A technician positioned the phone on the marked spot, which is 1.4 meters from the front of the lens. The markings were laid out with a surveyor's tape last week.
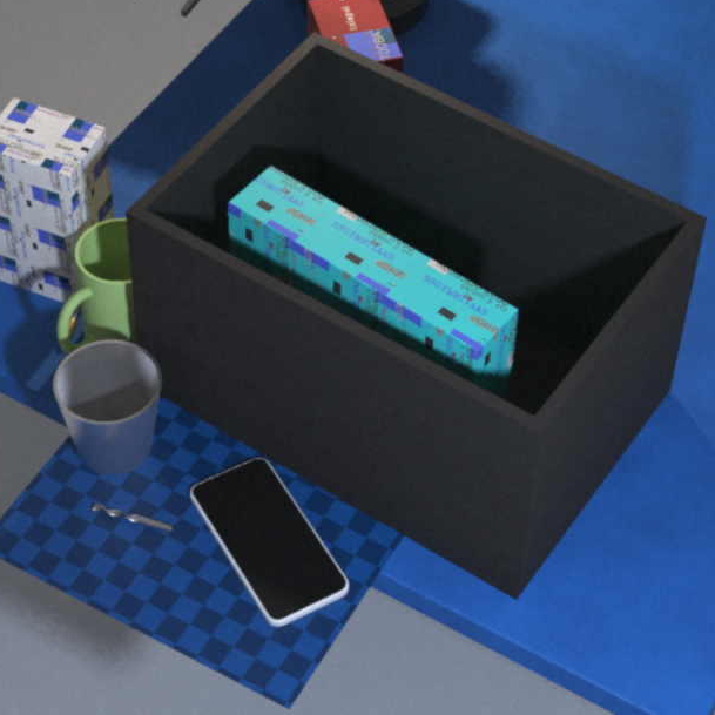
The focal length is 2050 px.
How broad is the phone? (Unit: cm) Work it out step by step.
Depth: about 140.0 cm (your figure)
Edge pixels: (231, 564), (305, 517)
Apparent size = sqrt((305 - 231)^2 + (564 - 517)^2) = 88 px
Physical size = depth * apparent size / focal length = 140.0 * 88 / 2050 = 6.0 cm
